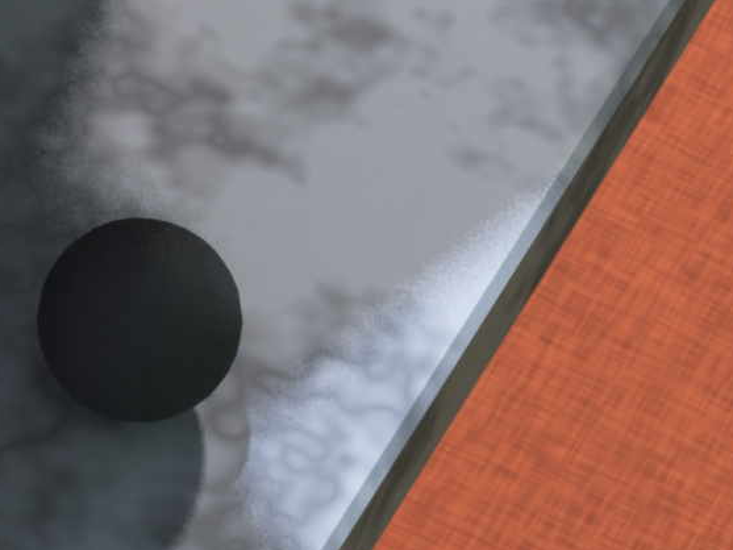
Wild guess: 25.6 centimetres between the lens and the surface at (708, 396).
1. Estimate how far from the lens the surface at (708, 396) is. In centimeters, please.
~166 centimetres
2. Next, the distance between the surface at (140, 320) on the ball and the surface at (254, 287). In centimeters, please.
~4.7 centimetres
